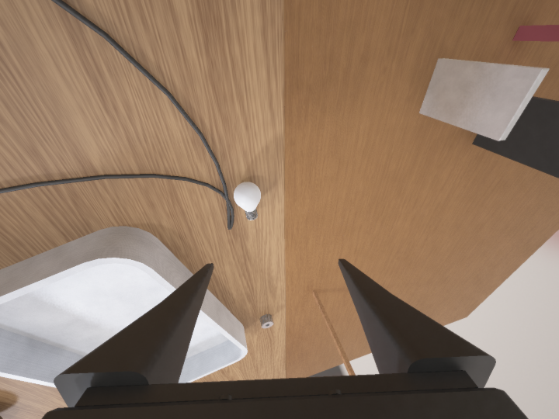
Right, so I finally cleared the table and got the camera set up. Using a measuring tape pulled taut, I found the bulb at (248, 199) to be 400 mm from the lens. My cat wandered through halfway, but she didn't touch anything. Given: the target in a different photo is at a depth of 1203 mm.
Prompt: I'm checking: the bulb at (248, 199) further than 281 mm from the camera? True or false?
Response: True.

